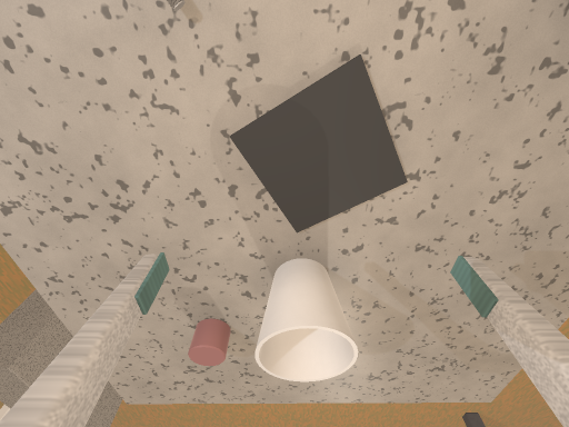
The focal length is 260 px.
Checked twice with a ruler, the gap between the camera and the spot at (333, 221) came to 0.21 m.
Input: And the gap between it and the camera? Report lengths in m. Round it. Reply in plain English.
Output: The answer is 0.21 m.
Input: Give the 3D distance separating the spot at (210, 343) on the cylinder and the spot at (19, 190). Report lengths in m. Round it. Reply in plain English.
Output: I get 0.2 m.
